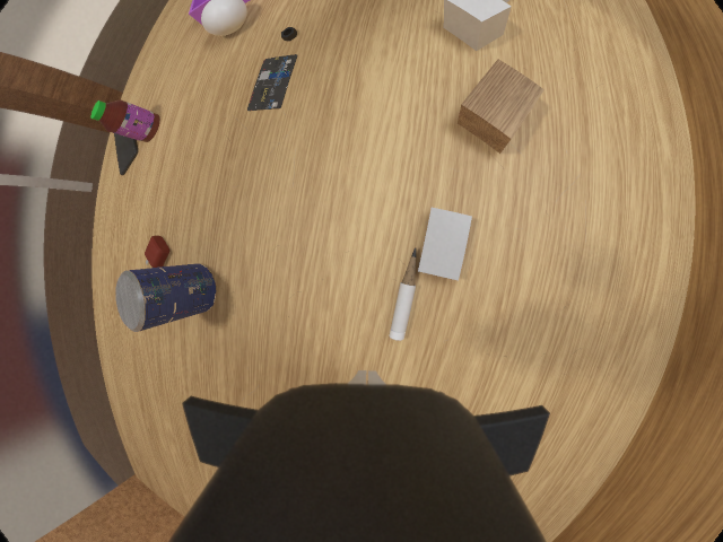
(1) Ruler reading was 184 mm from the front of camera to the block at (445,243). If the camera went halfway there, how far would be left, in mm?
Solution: That comes to 92 mm.
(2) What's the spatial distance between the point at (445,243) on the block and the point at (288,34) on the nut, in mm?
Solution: A string stretched from the point at (445,243) on the block to the point at (288,34) on the nut would measure 262 mm.
